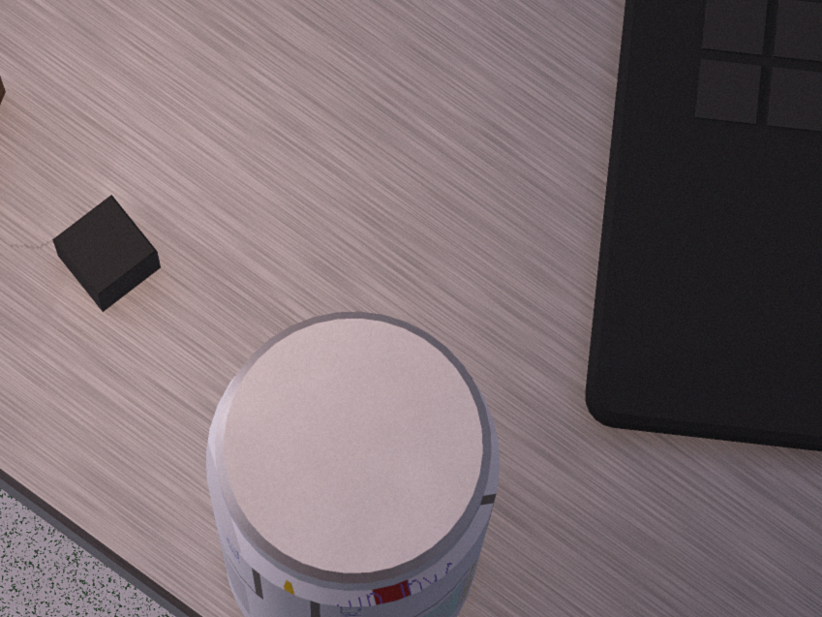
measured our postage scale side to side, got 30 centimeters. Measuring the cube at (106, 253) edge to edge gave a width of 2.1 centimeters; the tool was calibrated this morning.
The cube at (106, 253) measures 2.1 centimeters across.
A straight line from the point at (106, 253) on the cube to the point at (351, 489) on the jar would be 17.3 centimeters long.
